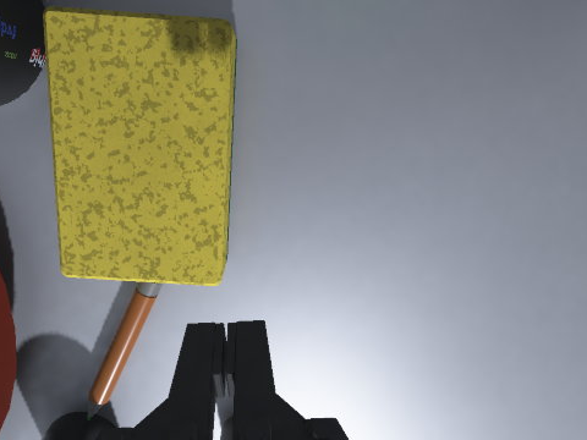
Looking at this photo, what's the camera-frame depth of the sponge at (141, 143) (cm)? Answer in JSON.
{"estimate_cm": 14.9}
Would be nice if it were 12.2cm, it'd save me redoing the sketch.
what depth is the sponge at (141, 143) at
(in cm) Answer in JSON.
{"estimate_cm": 14.9}
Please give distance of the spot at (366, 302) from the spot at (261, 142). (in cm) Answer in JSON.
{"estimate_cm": 9.4}
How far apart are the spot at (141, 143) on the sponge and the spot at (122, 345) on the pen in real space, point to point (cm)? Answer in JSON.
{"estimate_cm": 10.1}
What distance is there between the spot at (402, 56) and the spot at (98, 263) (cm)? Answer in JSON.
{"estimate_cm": 15.3}
